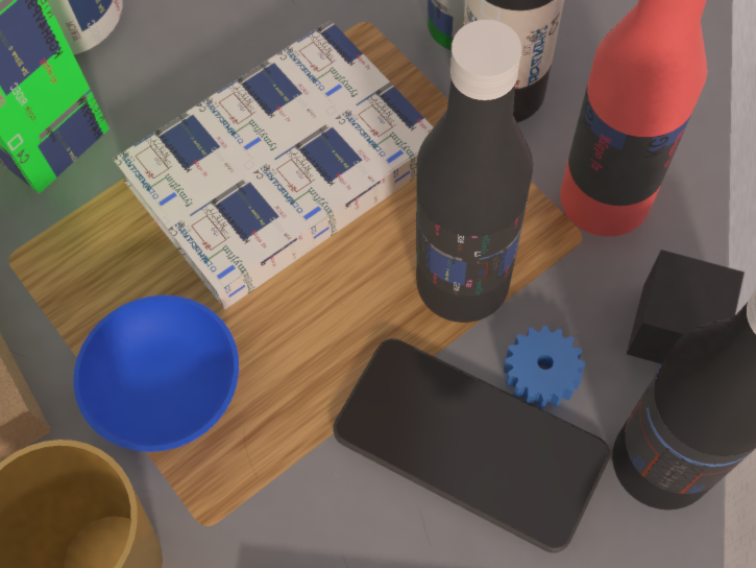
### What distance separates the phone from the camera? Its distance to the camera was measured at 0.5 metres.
0.5 metres

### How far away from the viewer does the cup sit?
about 0.48 metres

